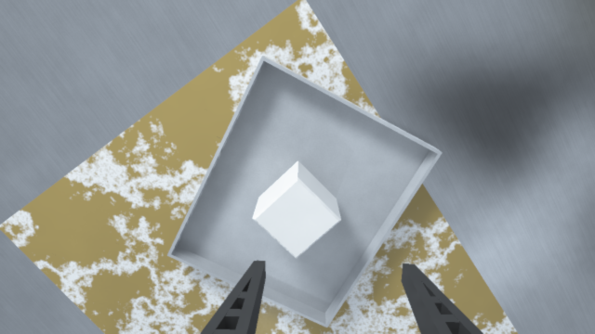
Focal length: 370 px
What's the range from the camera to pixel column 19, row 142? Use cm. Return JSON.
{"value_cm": 29}
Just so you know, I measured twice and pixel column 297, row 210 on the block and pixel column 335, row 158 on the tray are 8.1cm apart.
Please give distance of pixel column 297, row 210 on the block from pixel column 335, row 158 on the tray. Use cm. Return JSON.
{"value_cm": 8.1}
